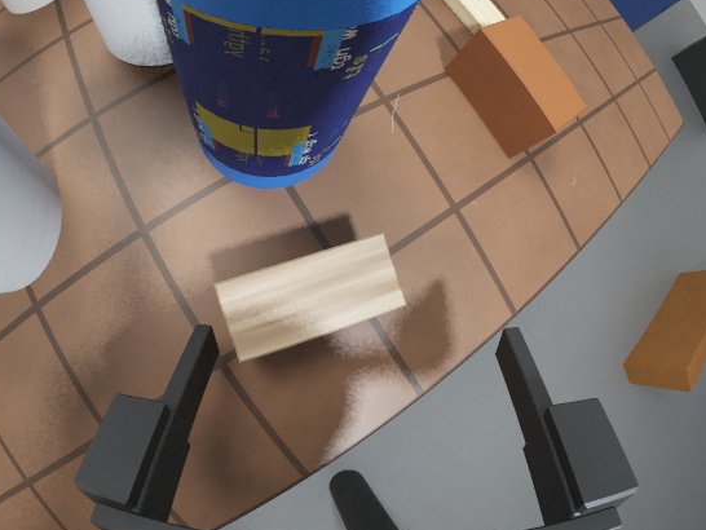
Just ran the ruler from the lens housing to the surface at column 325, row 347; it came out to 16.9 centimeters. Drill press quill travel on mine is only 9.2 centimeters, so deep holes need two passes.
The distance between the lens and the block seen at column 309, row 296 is 13.2 centimeters.
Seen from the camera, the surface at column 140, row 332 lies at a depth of 14.9 centimeters.
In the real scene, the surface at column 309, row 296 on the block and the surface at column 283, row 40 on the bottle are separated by 8.7 centimeters, point to point.
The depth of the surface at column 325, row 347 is 16.9 centimeters.
